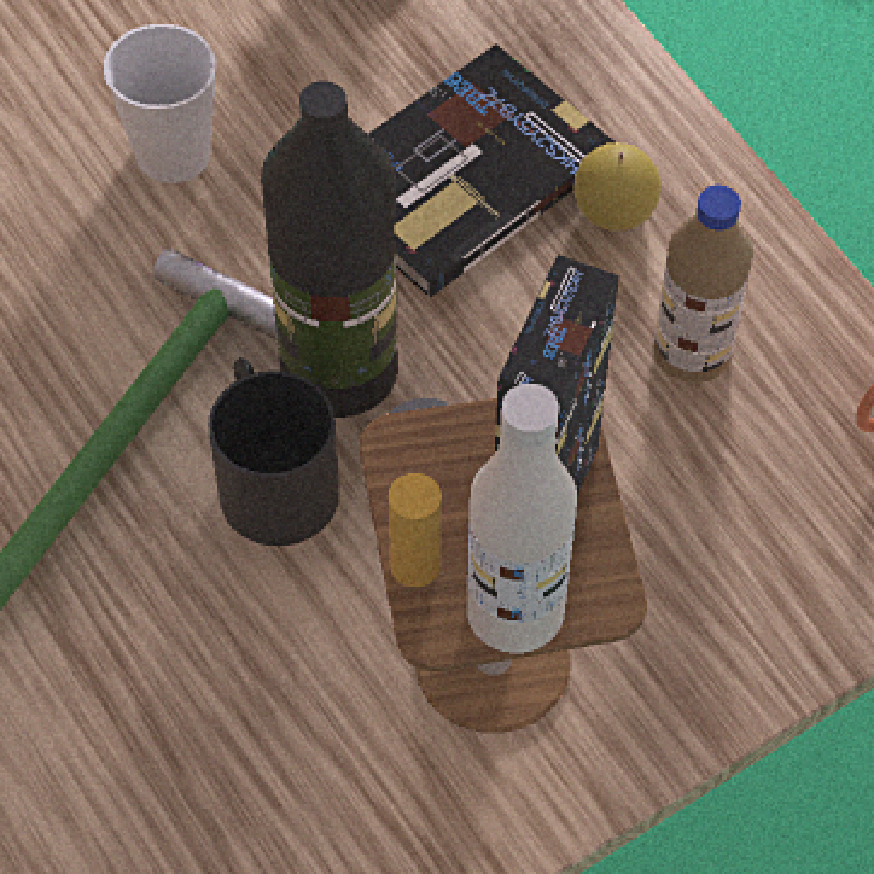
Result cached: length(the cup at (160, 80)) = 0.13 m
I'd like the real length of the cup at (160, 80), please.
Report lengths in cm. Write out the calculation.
Actual size: about 13.0 cm, as given
So the length is 13.0 cm.
